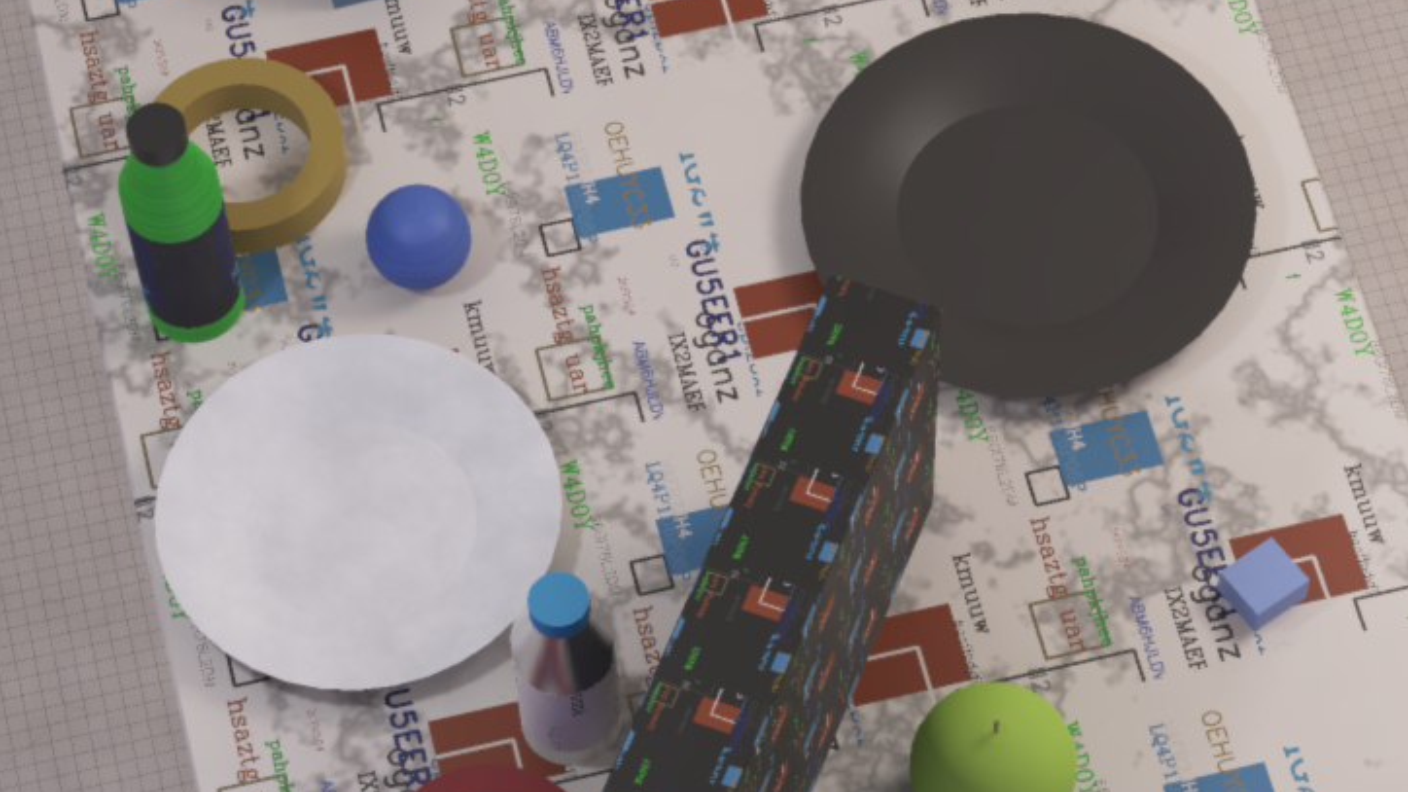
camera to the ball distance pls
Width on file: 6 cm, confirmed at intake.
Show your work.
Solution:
Actual span ≈ 6.0 cm (from the question)
Opposite edges: (366, 237), (471, 237)
Span in the image = 471 - 366 = 105 px
Focal length ≈ 4530 px
Distance = focal length * actual span / span in the image = 4530 * 6.0 / 105 = 258.9 cm
